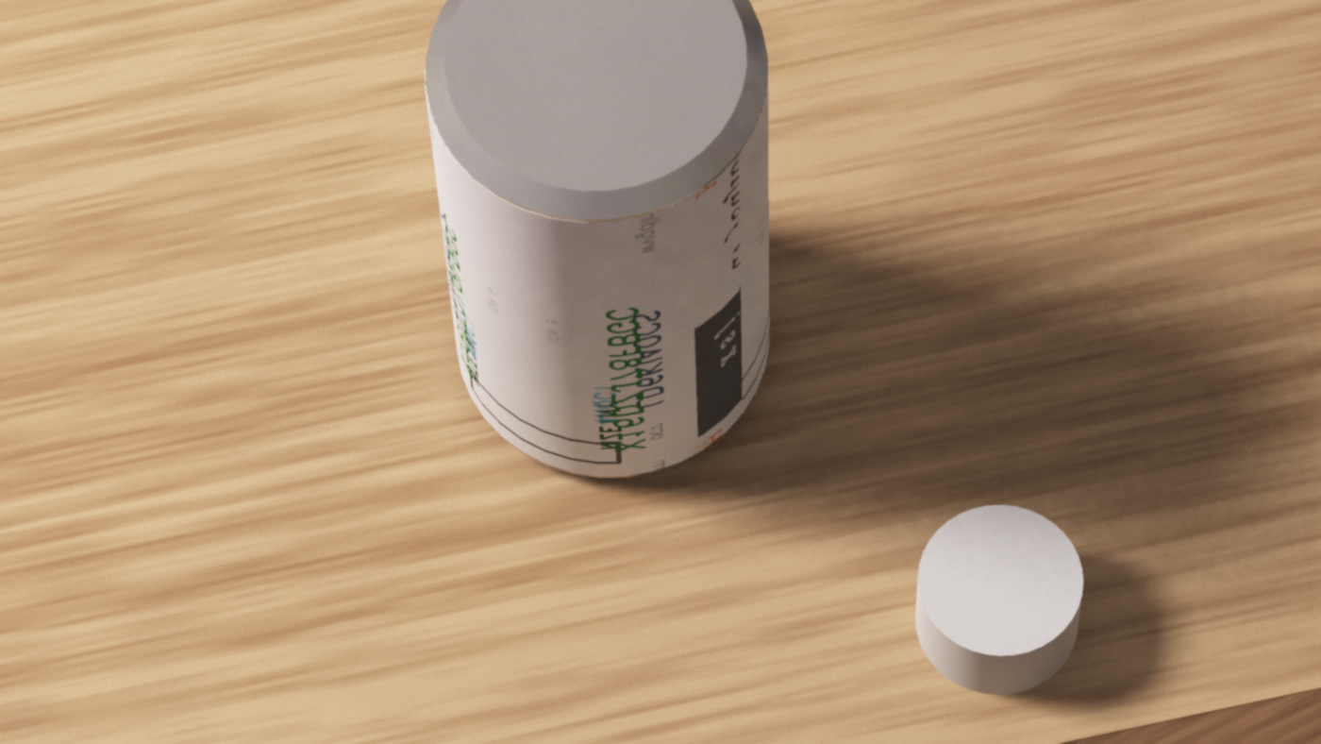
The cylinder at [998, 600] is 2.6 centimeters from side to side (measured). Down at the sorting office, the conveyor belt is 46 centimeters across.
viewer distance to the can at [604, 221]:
79.4 centimeters.
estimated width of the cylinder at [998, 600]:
2.6 centimeters.
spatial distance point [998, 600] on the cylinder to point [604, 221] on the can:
10.2 centimeters.
